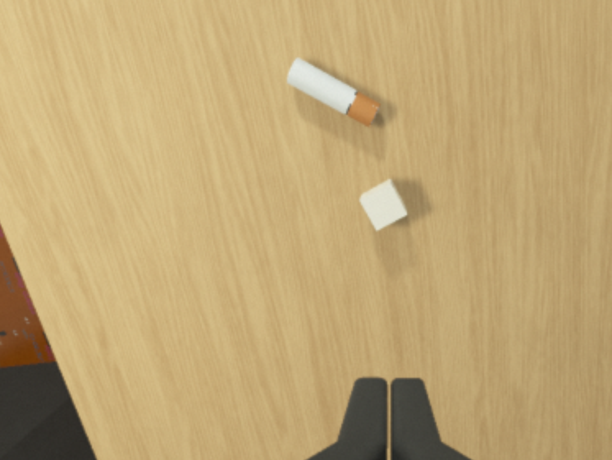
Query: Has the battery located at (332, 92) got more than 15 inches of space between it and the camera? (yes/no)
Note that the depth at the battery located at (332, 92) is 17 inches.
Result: yes
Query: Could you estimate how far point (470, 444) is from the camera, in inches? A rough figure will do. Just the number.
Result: 20
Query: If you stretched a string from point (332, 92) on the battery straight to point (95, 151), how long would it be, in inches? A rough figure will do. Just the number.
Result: 9
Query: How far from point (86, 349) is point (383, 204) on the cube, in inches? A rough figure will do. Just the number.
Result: 15
